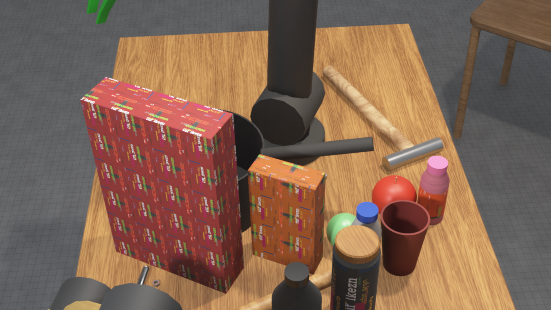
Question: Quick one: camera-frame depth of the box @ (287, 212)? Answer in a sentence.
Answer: Seen from the camera, the box @ (287, 212) lies at a depth of 105 cm.

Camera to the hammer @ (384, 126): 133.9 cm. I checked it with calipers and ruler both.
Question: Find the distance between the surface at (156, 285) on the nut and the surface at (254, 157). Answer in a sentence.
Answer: In the real scene, the surface at (156, 285) on the nut and the surface at (254, 157) are separated by 27.5 cm, point to point.

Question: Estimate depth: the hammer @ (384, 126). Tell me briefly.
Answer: Measured from the camera, the hammer @ (384, 126) is 133.9 cm away.

